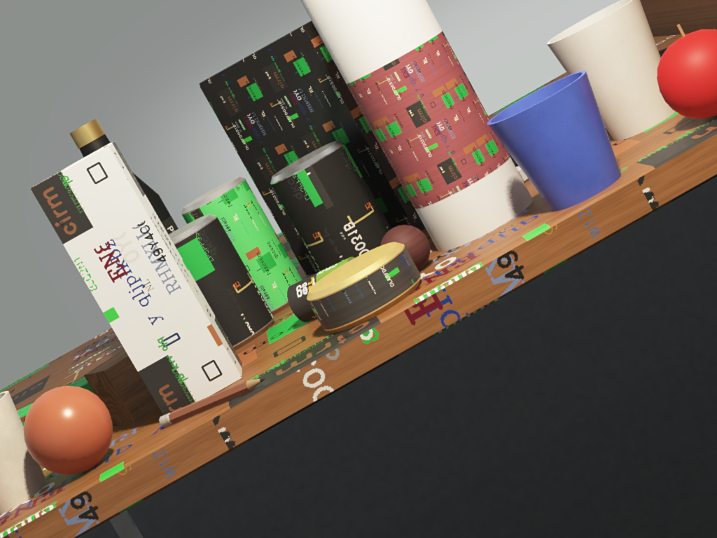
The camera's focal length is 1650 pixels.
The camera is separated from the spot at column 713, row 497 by 296 cm.
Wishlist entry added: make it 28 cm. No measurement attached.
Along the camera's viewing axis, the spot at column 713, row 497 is 296 cm out.
